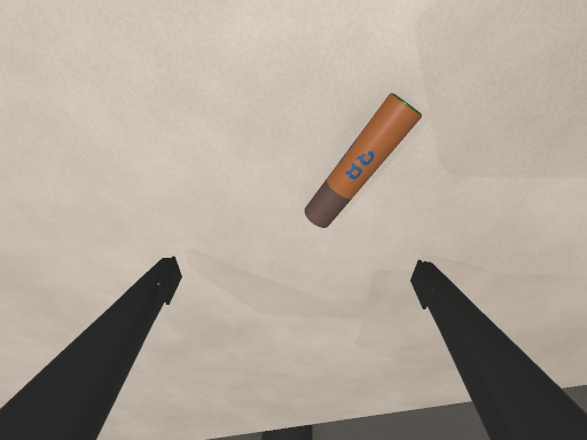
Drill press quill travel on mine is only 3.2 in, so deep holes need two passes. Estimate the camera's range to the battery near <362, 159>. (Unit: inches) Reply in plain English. The battery near <362, 159> has a depth from the camera of 2.9 in.
